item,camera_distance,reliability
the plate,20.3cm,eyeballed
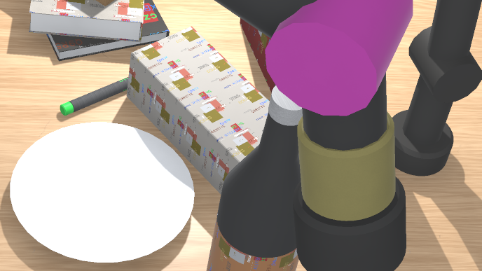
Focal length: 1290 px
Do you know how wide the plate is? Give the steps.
Distance from the camera: about 124.0 cm
Edge pixels: (10, 192), (193, 192)
Apparent span = 193 - 10 = 183 px
Physical span = distance from the camera * apparent span / focal length = 124.0 * 183 / 1290 = 17.6 cm
